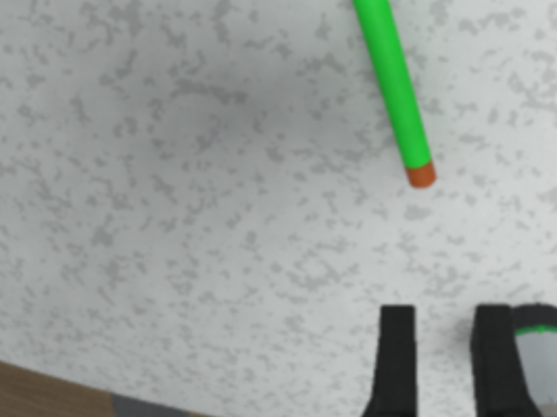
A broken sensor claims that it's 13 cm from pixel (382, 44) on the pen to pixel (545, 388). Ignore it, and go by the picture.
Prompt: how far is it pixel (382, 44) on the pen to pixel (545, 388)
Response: About 16.1 cm.

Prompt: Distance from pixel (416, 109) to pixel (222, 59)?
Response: About 7 cm.

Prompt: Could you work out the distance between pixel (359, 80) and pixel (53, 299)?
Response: About 21.6 cm.

